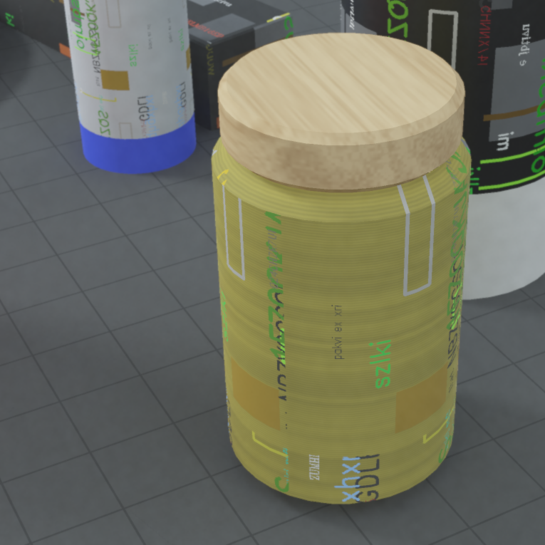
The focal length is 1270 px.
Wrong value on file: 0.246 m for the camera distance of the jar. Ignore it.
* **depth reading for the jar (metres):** 0.29
